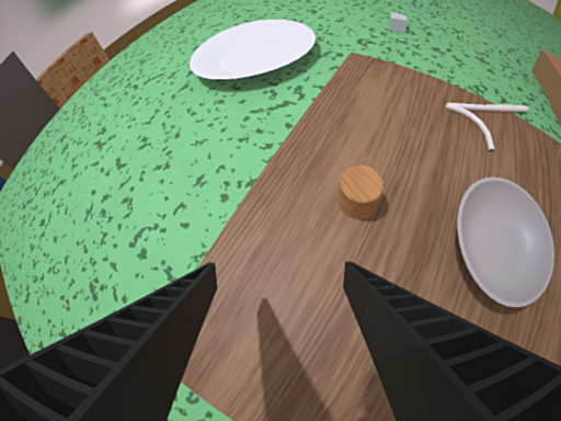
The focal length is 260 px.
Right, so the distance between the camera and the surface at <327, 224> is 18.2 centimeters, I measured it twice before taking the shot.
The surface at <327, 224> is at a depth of 18.2 centimeters.
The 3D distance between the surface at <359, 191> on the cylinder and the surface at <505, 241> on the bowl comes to 13 centimeters.
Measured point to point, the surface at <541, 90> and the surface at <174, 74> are 56.7 centimeters apart.
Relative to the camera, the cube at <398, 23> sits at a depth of 28.5 centimeters.
